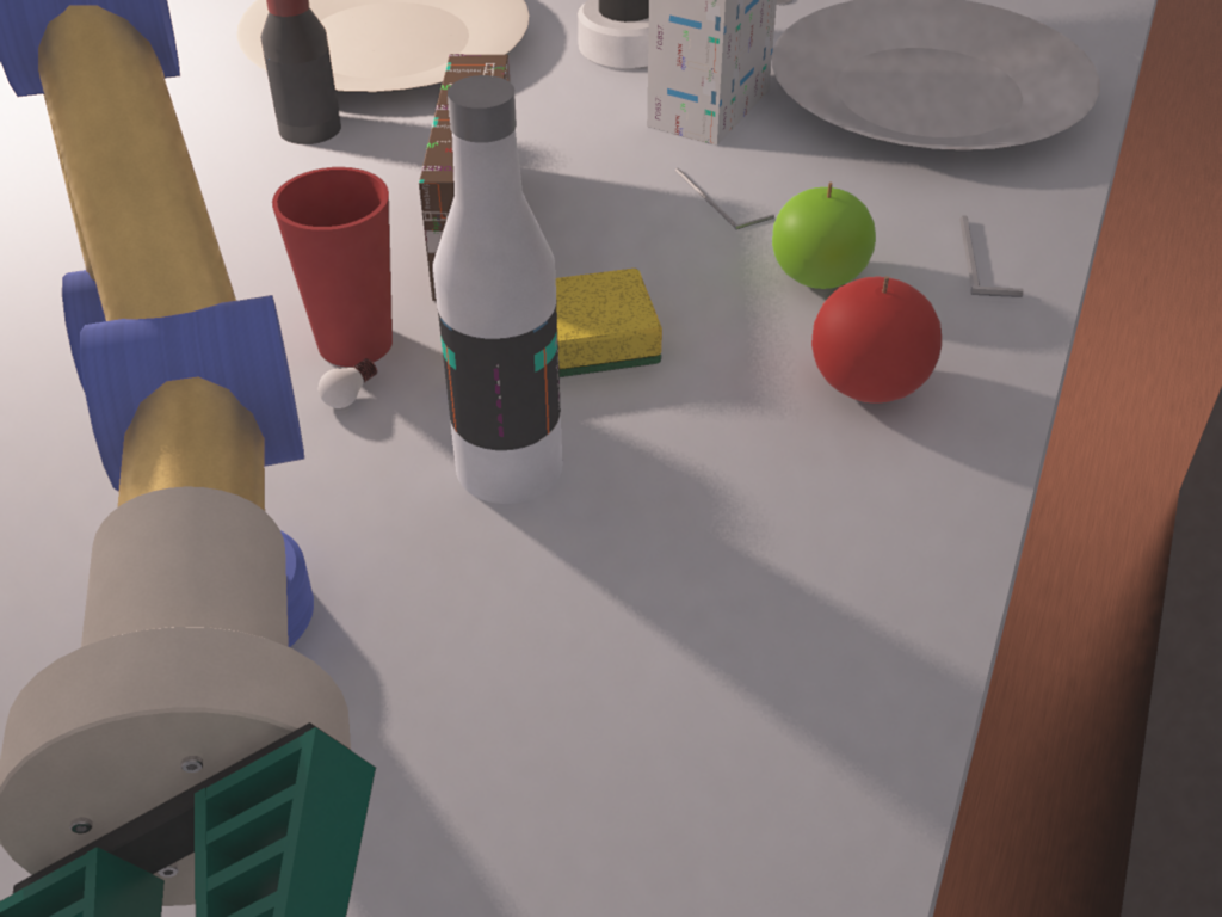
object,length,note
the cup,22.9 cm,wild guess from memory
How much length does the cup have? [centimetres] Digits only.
11.7
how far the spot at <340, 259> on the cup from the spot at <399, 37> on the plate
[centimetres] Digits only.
44.5
